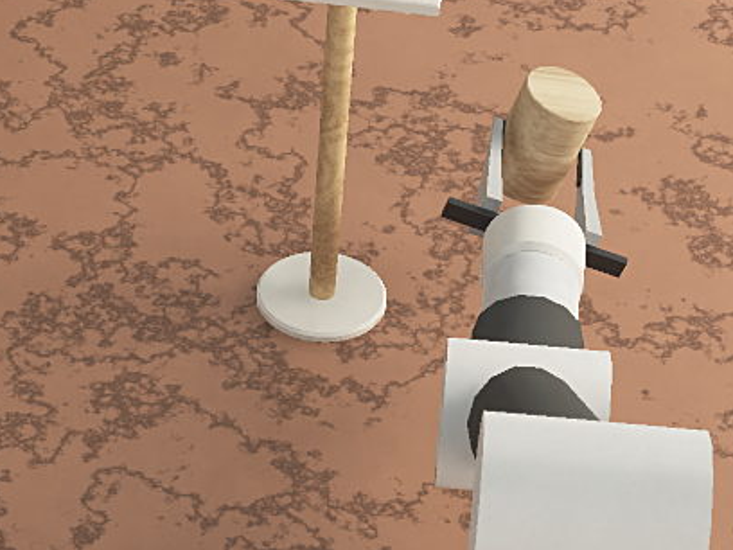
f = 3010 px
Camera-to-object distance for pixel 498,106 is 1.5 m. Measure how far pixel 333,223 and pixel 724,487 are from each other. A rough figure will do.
0.2 m.

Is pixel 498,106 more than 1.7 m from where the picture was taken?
No.

